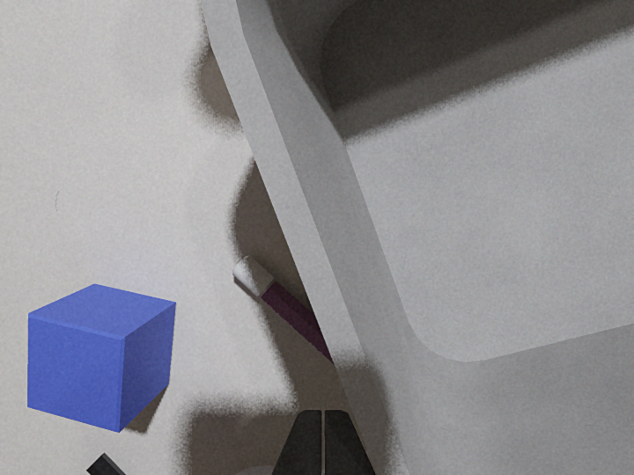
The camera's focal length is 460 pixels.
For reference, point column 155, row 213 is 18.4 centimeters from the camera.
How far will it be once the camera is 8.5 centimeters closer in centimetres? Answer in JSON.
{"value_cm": 9.9}
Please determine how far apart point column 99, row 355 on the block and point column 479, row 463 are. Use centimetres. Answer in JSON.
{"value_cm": 12.3}
